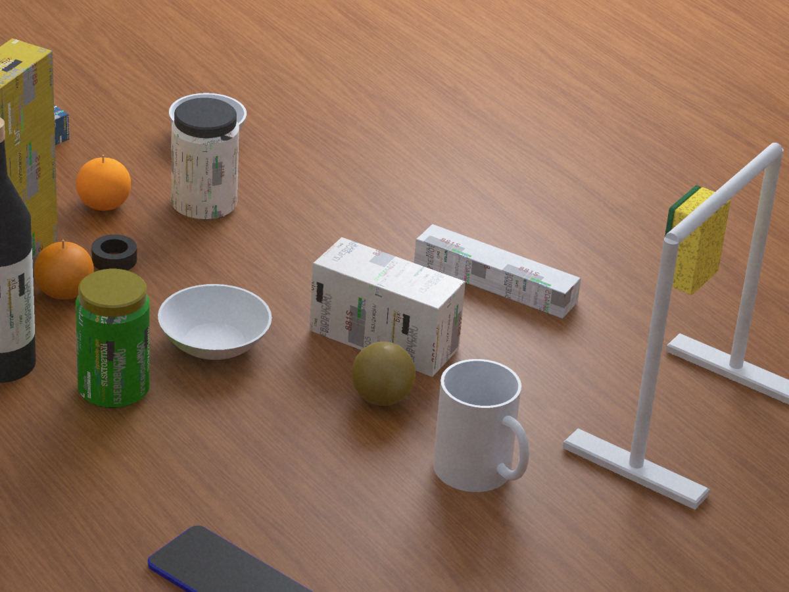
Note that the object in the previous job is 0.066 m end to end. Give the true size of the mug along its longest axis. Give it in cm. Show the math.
Depth: about 229.8 cm
Edge pixels: (478, 491), (490, 360)
Size in pixels = sqrt((490 - 478)^2 + (491 - 360)^2) = 132 px
Focal length: about 2230 px
Actual size = depth * size in pixels / focal length = 229.8 * 132 / 2230 = 13.6 cm
